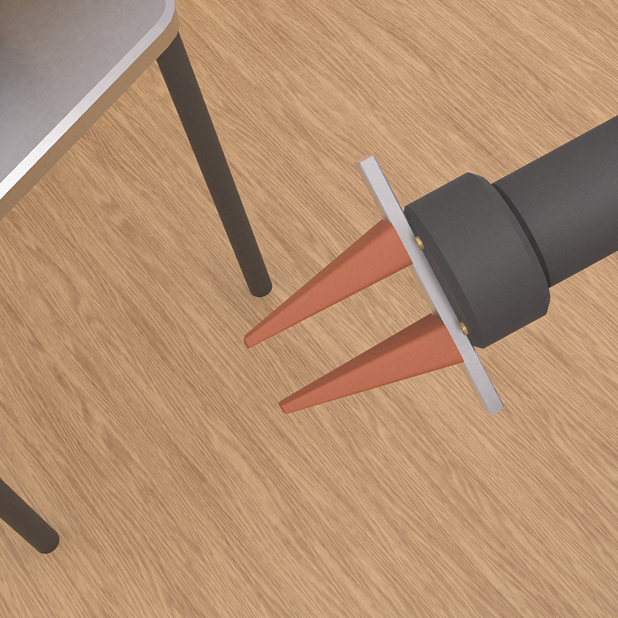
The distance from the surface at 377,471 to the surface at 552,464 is 18.4 cm.
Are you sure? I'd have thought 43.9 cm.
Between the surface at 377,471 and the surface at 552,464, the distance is 18.4 cm.
